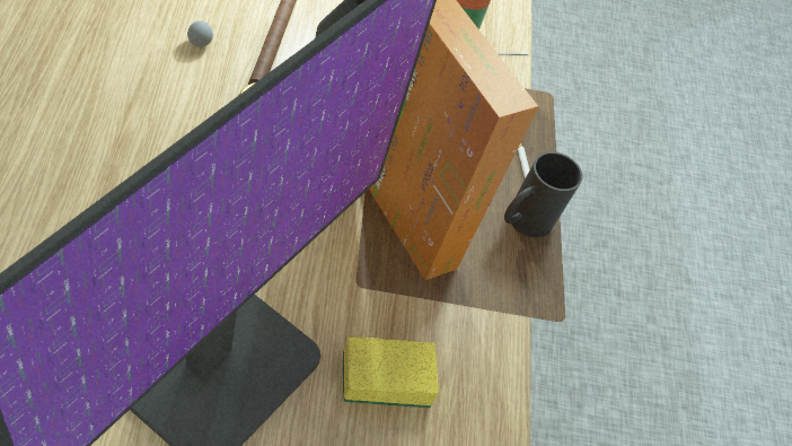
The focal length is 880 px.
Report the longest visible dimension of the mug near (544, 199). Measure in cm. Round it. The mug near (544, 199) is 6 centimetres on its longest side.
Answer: It's 6 centimetres.
